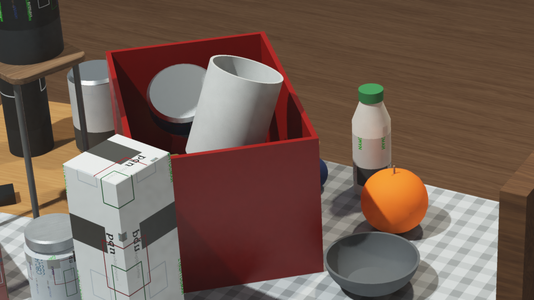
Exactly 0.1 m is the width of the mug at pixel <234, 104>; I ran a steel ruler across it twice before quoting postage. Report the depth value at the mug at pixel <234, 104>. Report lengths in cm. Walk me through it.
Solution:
Real span: about 10.0 cm (from the question)
Edge pixels: (198, 101), (271, 120)
Apparent span = sqrt((271 - 198)^2 + (120 - 101)^2) = 75 px
Focal length: about 1350 px
Depth = focal length * real span / apparent span = 1350 * 10.0 / 75 = 180.0 cm
